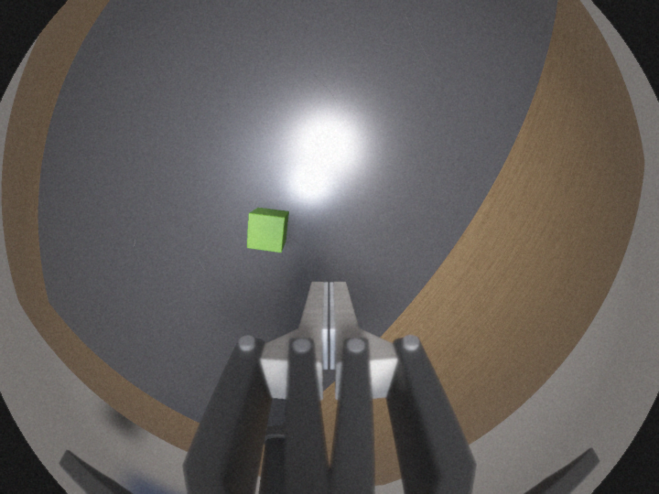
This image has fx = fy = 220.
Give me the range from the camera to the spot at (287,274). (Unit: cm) 19cm
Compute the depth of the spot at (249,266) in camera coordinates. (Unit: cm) 18.6cm
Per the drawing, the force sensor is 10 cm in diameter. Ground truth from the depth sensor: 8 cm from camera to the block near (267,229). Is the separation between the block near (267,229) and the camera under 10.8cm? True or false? True
